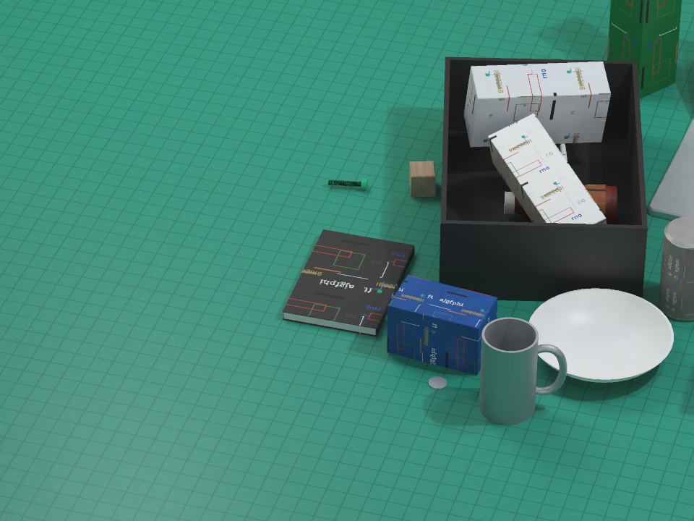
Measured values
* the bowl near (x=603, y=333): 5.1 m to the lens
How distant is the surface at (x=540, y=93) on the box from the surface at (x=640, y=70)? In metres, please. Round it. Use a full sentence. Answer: The surface at (x=540, y=93) on the box and the surface at (x=640, y=70) are 0.4 m apart.
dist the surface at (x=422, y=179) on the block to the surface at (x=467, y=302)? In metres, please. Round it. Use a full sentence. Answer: In the real scene, the surface at (x=422, y=179) on the block and the surface at (x=467, y=302) are separated by 0.4 m, point to point.
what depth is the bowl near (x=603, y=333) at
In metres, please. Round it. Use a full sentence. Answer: Along the camera's viewing axis, the bowl near (x=603, y=333) is 5.1 m out.
